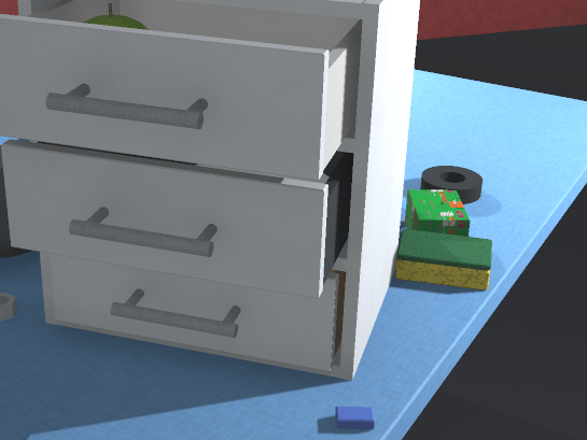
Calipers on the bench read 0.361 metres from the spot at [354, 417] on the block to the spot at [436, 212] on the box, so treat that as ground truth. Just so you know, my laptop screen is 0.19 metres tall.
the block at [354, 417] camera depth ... 0.824 metres
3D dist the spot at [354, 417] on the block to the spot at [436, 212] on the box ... 0.361 metres
